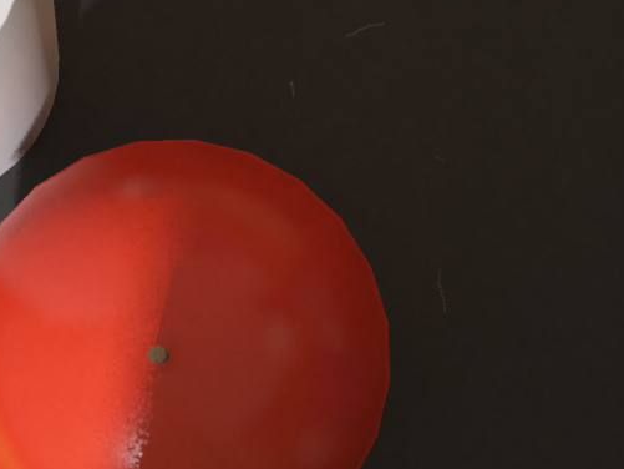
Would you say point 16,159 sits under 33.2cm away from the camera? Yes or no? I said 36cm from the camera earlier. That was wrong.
Yes
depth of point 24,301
22.6cm
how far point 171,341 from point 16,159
8cm
